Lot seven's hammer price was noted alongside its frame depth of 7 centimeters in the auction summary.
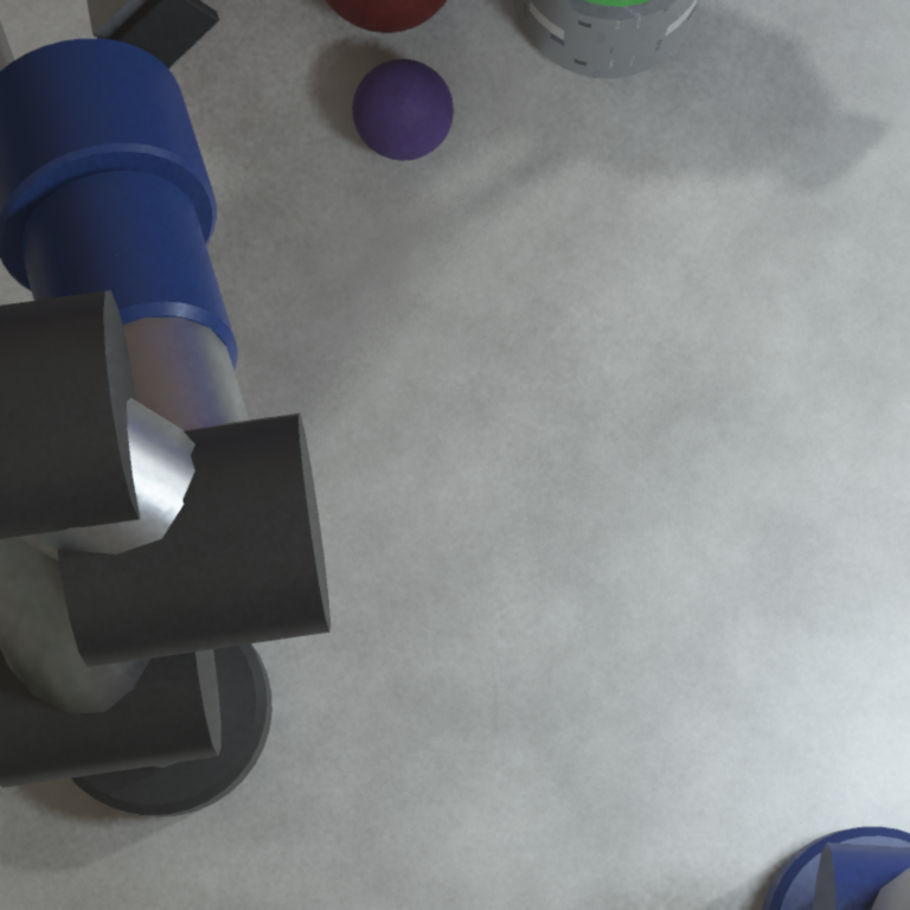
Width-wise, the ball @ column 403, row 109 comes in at 4.2 centimeters.
